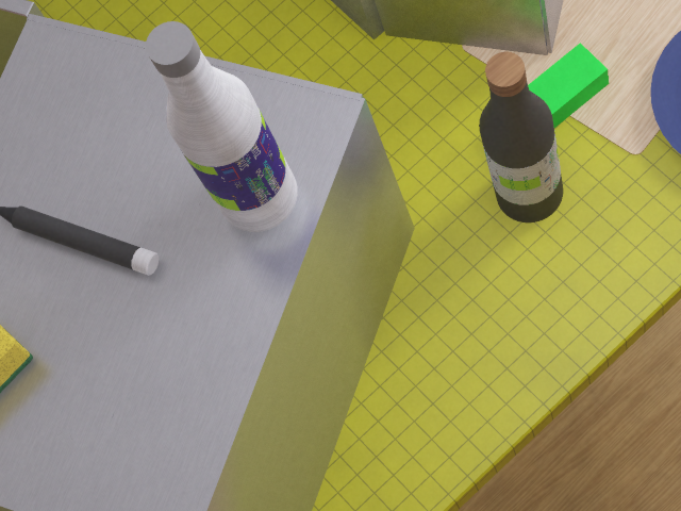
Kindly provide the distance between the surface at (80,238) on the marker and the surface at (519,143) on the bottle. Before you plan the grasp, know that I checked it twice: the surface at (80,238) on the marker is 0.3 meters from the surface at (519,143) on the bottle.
0.3 meters
